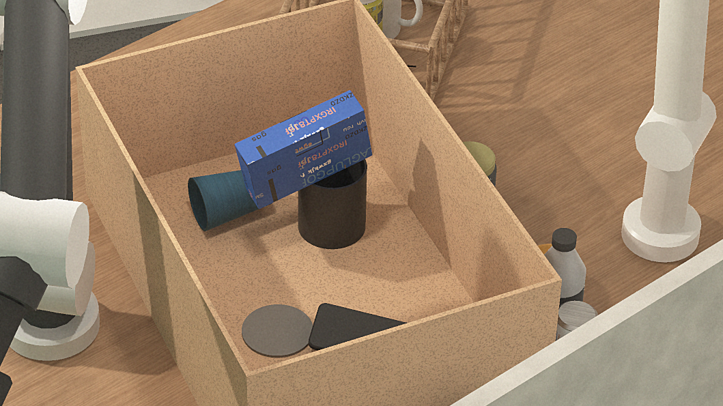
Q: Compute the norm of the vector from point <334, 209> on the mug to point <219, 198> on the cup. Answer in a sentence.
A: From point <334, 209> on the mug to point <219, 198> on the cup it is 16 centimetres.
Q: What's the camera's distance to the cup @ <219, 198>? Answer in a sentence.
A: The distance between the lens and the cup @ <219, 198> is 298 centimetres.
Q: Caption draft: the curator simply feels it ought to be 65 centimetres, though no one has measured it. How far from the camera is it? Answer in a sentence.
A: Relative to the camera, the cup @ <219, 198> sits at a depth of 298 centimetres.
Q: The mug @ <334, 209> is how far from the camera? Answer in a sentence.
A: The scene depth at the mug @ <334, 209> is 296 centimetres.
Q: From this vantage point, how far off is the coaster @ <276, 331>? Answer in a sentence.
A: Relative to the camera, the coaster @ <276, 331> sits at a depth of 288 centimetres.
